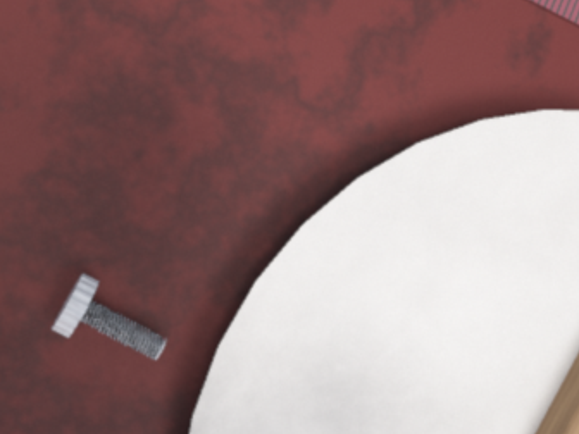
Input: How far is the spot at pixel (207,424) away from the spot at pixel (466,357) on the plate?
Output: Roughly 3.7 inches.
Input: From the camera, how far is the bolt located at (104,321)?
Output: 10.3 inches.
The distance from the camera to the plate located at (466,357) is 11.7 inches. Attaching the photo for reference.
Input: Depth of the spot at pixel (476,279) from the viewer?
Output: The camera is 11.7 inches from the spot at pixel (476,279).
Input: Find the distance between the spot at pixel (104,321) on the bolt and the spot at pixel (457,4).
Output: 6.2 inches
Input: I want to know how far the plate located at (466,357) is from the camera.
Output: From what you told me, 11.7 inches.
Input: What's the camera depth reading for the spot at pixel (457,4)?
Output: The camera is 11.7 inches from the spot at pixel (457,4).
